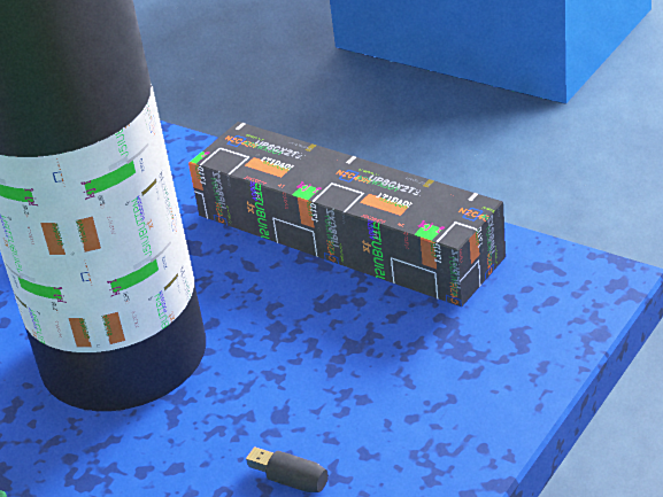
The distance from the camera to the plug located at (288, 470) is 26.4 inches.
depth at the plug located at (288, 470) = 26.4 inches.
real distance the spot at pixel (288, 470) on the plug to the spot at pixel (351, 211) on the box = 6.4 inches.
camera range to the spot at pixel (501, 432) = 27.2 inches.
